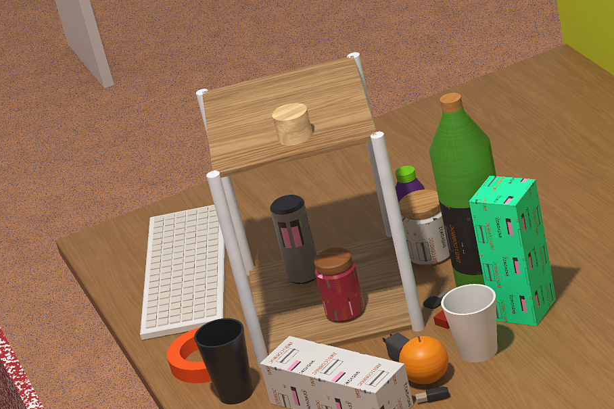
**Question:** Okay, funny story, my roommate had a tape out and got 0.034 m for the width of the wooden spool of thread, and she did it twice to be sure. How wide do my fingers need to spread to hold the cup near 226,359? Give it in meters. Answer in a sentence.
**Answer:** The cup near 226,359 measures 0.06 m across.

